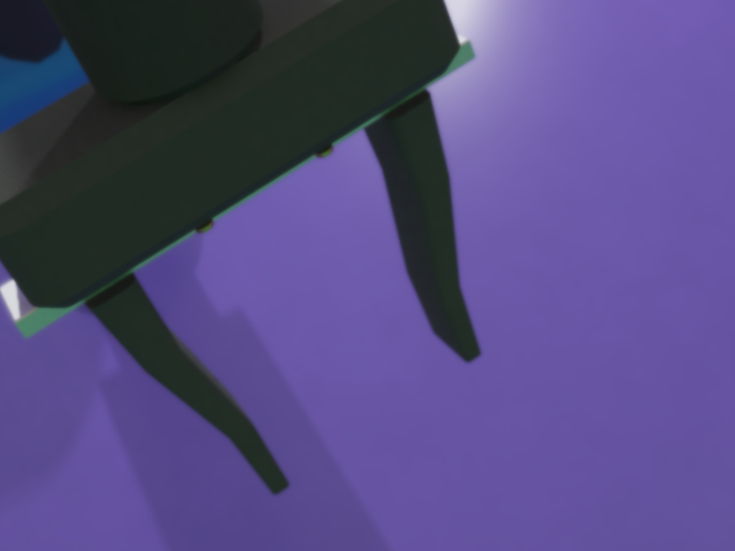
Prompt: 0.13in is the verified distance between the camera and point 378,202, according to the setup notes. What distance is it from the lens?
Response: It looks closer to 32.7in, so I'd double-check that 0.13in.

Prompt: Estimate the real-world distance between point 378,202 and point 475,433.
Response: 7.4in

